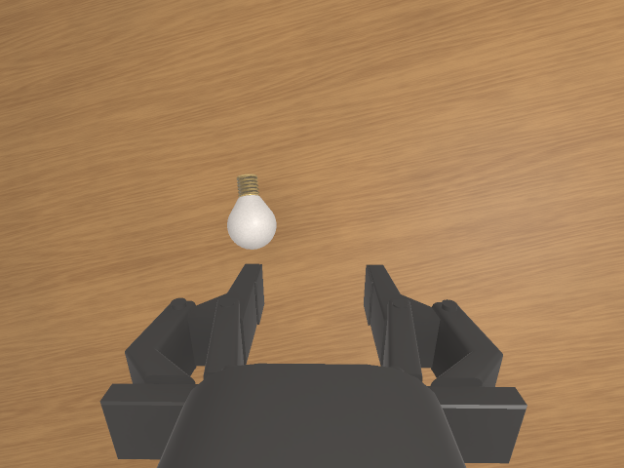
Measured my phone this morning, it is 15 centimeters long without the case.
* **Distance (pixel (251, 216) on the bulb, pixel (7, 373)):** 19 centimeters
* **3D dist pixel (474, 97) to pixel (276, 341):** 18 centimeters
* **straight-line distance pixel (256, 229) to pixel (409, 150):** 10 centimeters
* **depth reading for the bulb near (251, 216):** 18 centimeters
